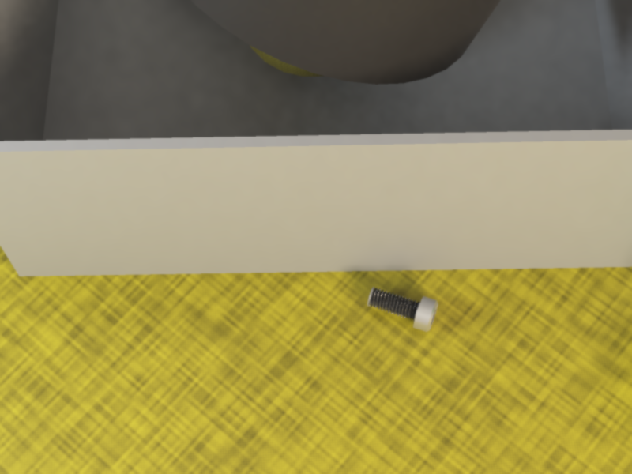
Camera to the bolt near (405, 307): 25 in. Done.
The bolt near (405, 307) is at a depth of 25 in.
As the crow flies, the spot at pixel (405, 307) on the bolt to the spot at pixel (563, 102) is 6.5 in.
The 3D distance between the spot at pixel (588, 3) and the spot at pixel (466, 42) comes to 6.6 in.
